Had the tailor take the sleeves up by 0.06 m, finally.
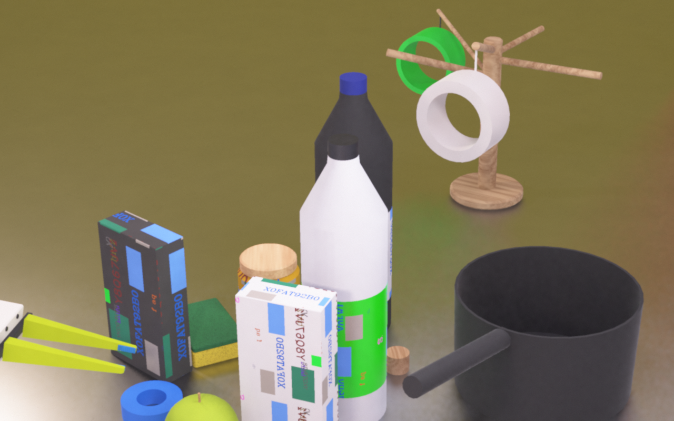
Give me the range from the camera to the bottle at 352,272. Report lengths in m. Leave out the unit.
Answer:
1.25
